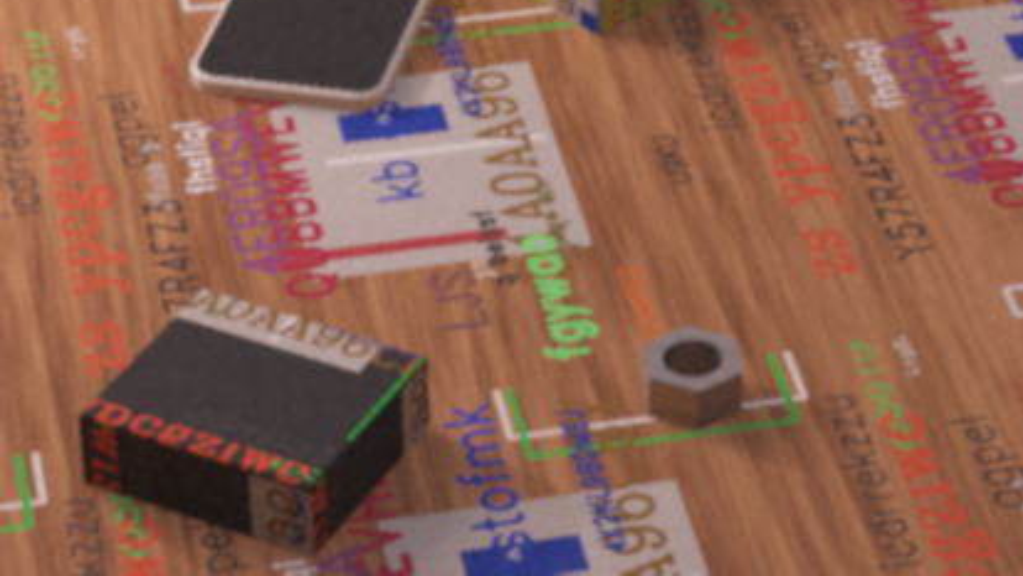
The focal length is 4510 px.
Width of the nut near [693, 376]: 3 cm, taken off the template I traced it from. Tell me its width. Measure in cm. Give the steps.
Physical span = 3.0 cm, as given
Answer: 3.0 cm
